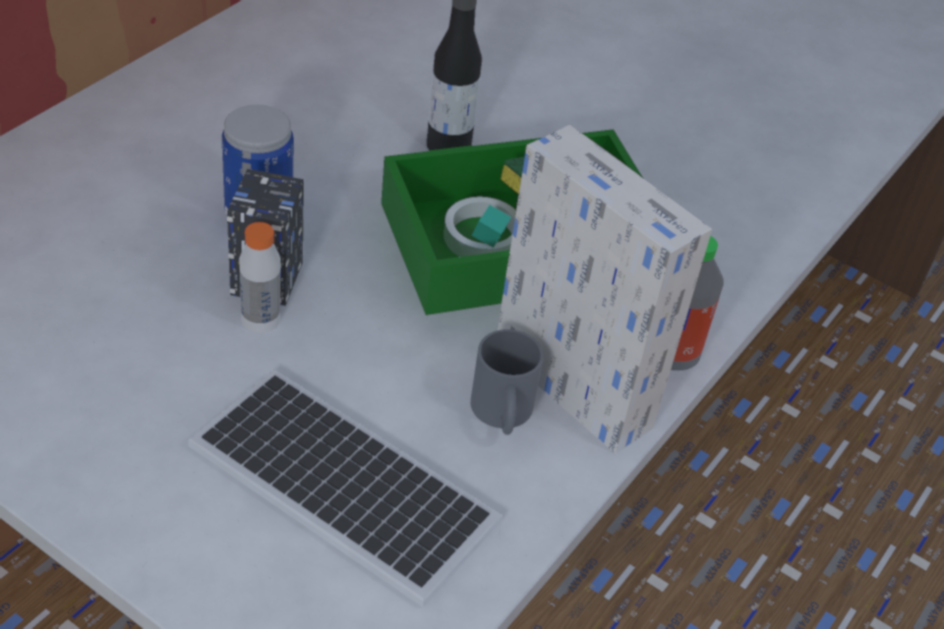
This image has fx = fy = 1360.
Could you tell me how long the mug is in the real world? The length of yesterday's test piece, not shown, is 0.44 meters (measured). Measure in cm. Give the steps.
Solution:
Distance from the camera: about 144.1 cm
Edge pixels: (497, 427), (514, 330)
Apparent size = sqrt((514 - 497)^2 + (427 - 330)^2) = 98 px
Real size = distance from the camera * apparent size / focal length = 144.1 * 98 / 1360 = 10.4 cm
